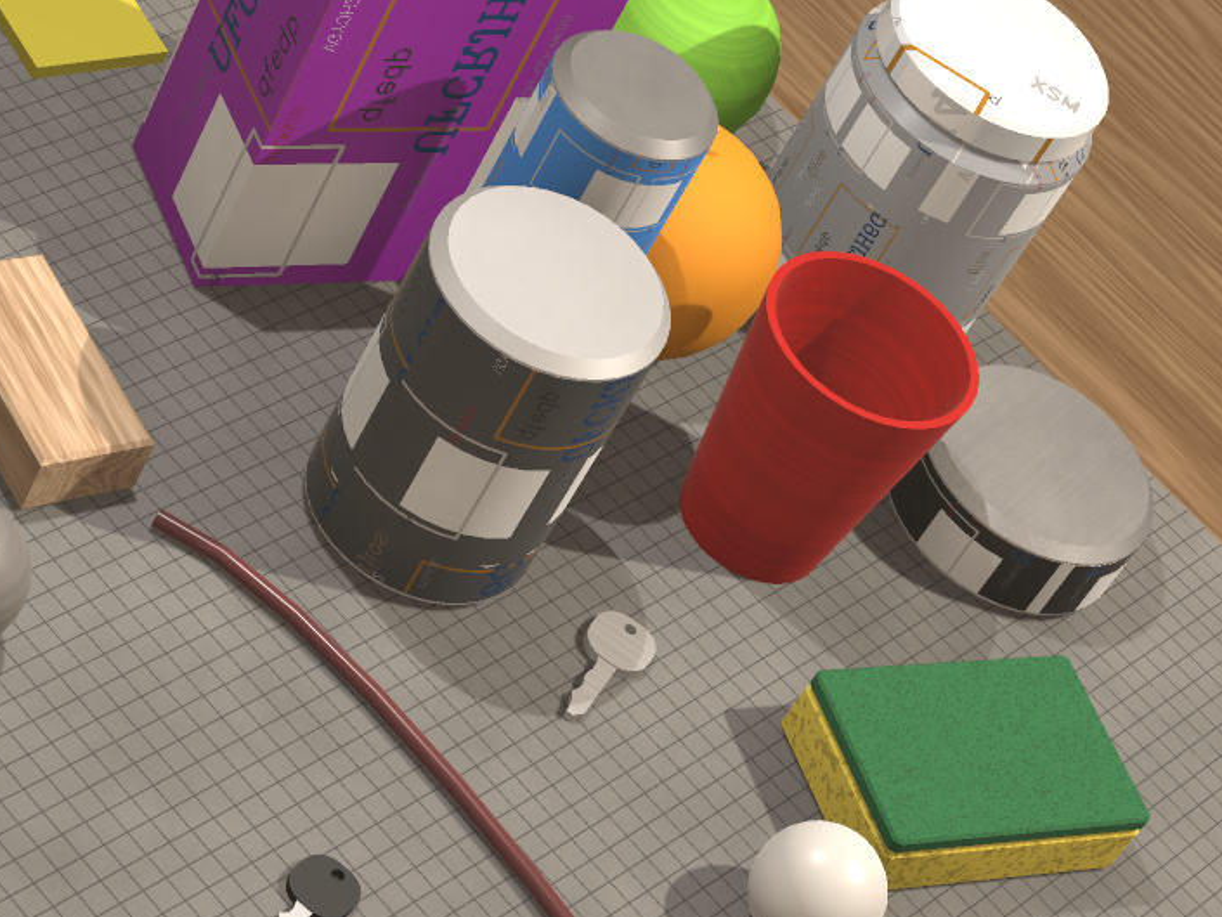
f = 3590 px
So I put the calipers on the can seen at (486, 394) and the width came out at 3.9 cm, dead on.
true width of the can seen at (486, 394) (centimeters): 3.9
